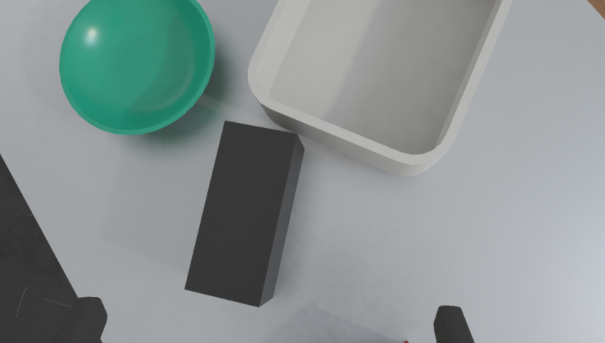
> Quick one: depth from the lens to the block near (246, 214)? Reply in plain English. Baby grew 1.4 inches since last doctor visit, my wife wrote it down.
Seen from the camera, the block near (246, 214) lies at a depth of 9.3 inches.
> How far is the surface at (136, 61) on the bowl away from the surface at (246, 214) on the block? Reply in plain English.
A string stretched from the surface at (136, 61) on the bowl to the surface at (246, 214) on the block would measure 5.4 inches.
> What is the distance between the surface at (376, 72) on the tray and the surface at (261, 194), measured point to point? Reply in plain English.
Going straight from the surface at (376, 72) on the tray to the surface at (261, 194) covers 4.2 inches.
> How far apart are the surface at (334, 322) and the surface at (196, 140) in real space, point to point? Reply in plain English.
The 3D distance between the surface at (334, 322) and the surface at (196, 140) comes to 5.5 inches.
